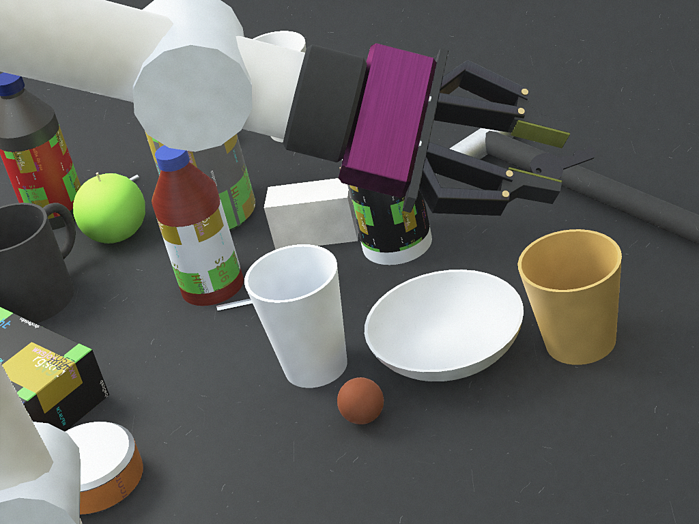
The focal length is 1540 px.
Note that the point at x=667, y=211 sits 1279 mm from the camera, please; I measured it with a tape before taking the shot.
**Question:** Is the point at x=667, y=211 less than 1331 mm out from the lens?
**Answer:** Yes

